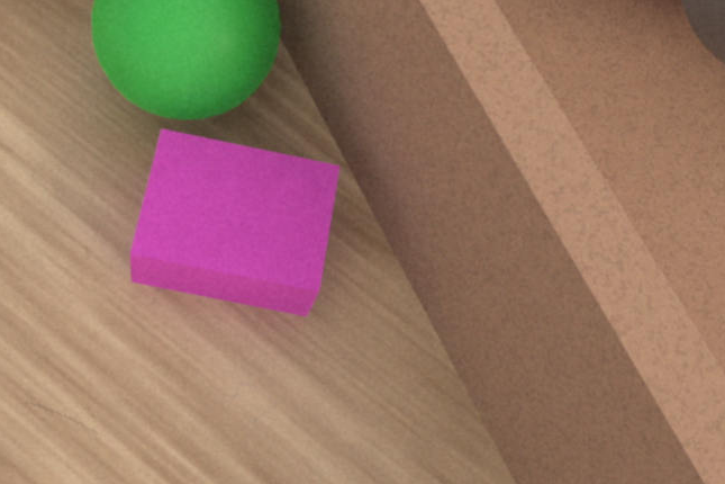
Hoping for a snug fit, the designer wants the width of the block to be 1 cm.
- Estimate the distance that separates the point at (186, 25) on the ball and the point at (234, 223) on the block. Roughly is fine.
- roughly 4 cm
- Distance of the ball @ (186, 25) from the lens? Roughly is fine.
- roughly 22 cm
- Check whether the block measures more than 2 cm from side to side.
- yes
